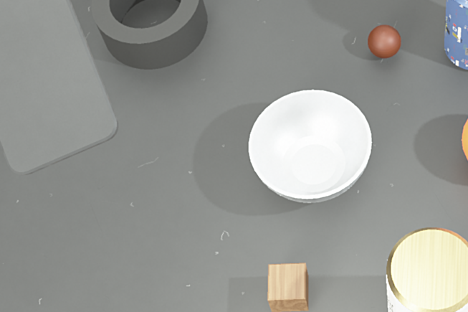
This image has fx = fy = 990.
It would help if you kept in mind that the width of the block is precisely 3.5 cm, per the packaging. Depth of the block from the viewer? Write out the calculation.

Physical size ≈ 3.5 cm (your figure)
Edge pixels: (268, 287), (308, 287)
Apparent size = 308 − 268 = 40 px
Distance from the camera = focal length × physical size / apparent size = 990 × 3.5 / 40 = 86.6 cm
